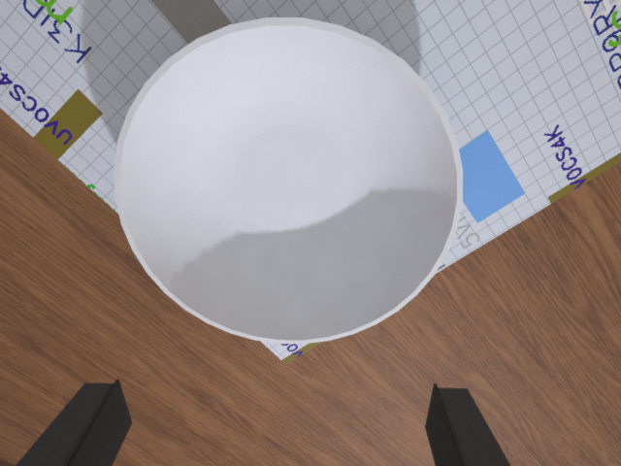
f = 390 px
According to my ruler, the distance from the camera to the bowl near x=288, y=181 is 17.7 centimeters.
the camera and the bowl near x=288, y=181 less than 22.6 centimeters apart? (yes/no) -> Yes
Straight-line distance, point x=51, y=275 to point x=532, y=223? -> 24.5 centimeters
